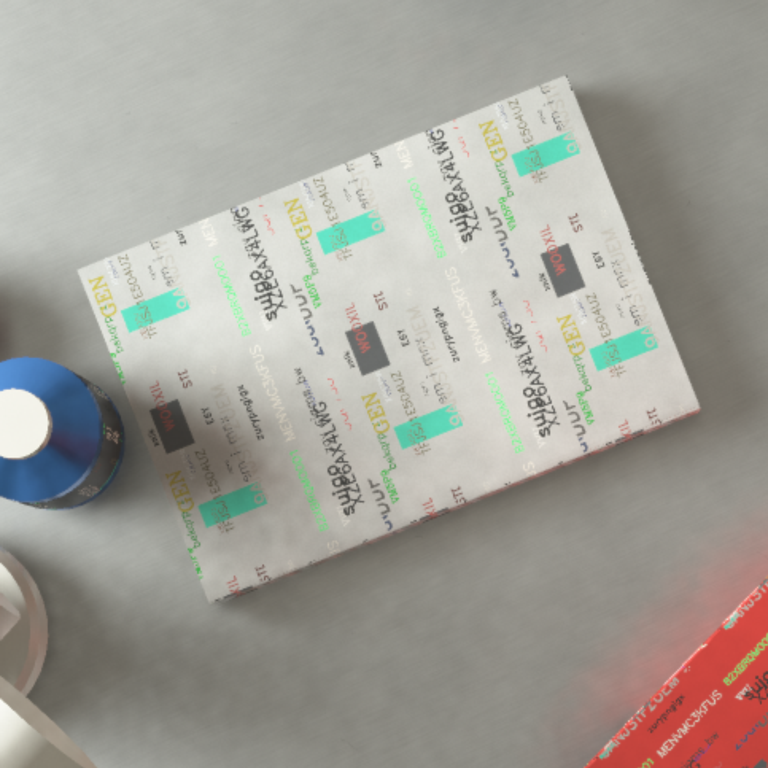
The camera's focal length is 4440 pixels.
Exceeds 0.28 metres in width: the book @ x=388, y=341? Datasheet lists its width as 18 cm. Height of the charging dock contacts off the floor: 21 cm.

no

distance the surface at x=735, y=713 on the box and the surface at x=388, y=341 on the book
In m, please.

It comes to 0.31 metres.

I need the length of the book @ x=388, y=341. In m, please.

0.26 metres end to end.

